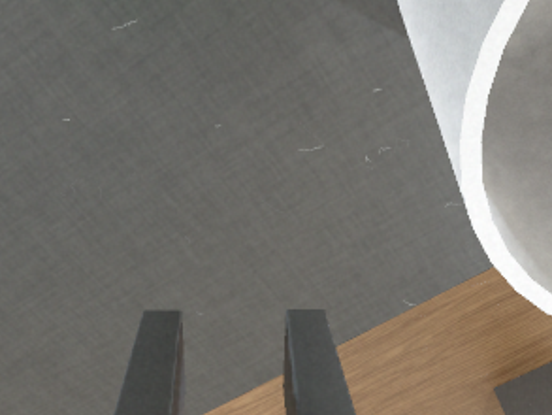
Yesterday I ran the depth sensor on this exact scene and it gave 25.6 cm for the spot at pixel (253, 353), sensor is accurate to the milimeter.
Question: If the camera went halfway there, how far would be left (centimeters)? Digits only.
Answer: 12.8

